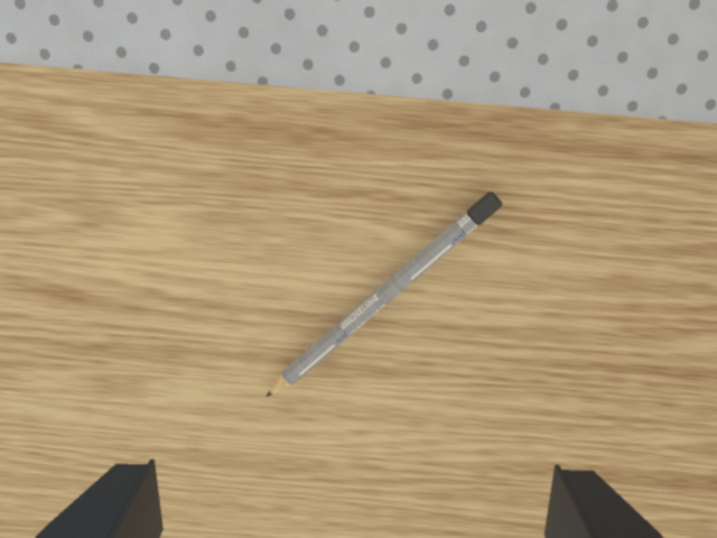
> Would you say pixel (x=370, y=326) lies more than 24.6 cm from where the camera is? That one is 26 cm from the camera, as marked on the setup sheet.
yes
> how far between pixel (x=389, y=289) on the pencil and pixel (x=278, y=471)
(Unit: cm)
11.5 cm
